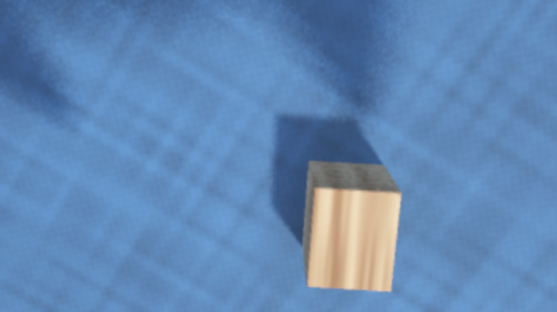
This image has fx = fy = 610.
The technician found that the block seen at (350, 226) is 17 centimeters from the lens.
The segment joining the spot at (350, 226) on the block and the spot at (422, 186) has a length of 4 centimeters.
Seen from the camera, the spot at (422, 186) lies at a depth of 20 centimeters.
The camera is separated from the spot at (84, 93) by 19 centimeters.
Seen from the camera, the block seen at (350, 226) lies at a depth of 17 centimeters.
